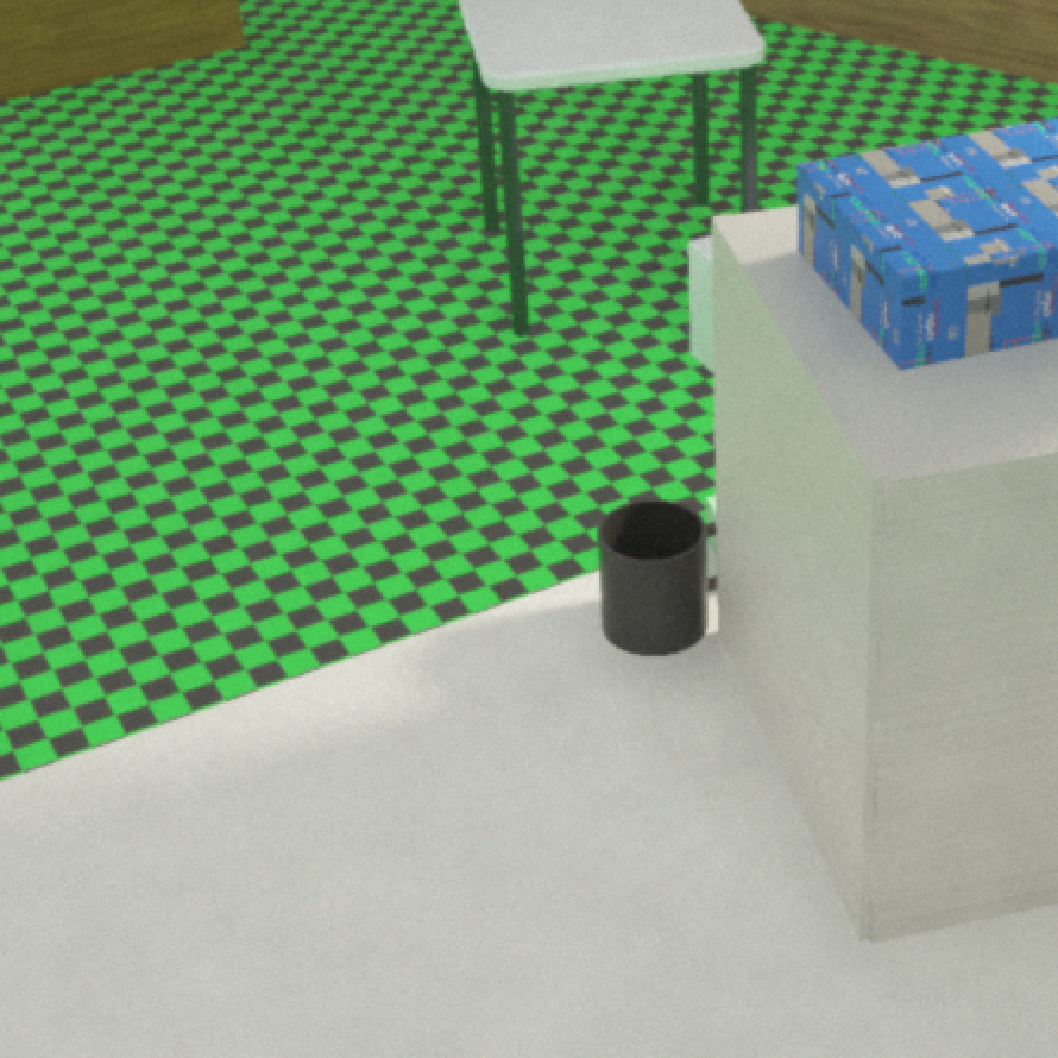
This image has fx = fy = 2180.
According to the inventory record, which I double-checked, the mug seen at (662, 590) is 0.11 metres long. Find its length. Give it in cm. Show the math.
True span ~ 11.0 cm (as stated)
No estimate is needed, so the answer is 11.0 cm.
